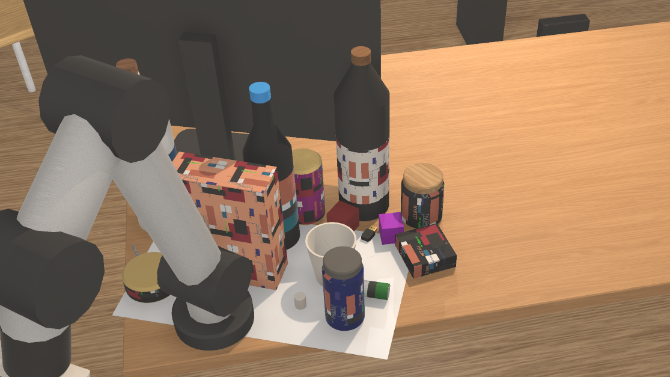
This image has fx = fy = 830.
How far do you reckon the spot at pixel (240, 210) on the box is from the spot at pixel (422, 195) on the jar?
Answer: 0.31 m
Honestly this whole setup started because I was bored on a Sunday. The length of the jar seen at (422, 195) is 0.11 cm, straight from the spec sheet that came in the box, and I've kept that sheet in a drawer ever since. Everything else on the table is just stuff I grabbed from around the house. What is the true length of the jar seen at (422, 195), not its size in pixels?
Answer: 0.11 cm can't be right. It looks like about 0.11 m.
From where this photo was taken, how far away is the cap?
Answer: 1.27 m
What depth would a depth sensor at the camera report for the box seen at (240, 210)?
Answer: 1.21 m
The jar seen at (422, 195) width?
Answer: 0.07 m
